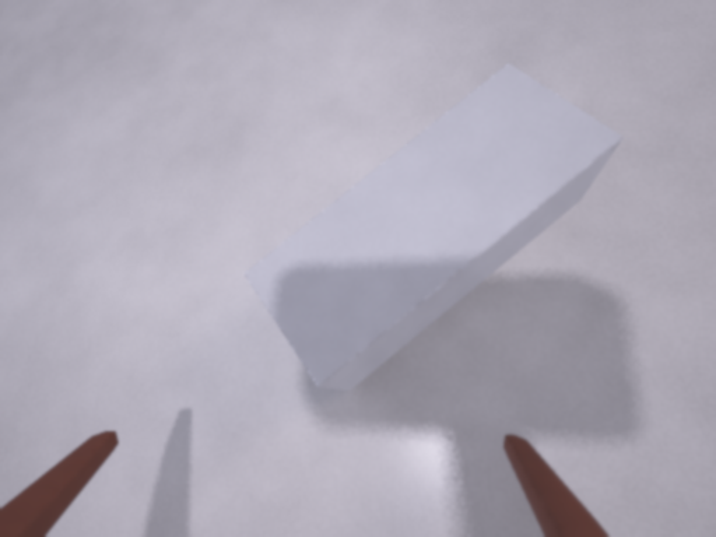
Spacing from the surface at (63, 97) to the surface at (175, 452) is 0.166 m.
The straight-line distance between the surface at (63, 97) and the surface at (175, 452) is 0.166 m.
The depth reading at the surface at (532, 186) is 0.074 m.
